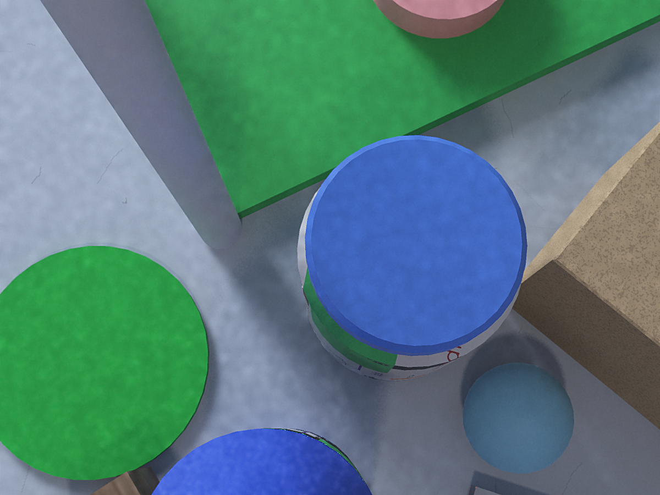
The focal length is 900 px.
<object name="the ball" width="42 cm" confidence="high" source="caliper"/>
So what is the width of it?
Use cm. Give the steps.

42 cm can't be right, so I'll go by the picture.
Distance from the camera ≈ 34.6 cm
Edges: (469, 442), (567, 393)
Apparent span = √((567 - 469)² + (442 - 393)²) = 110 px
Actual span = distance from the camera · apparent span / focal length = 34.6 · 110 / 900 = 4.2 cm
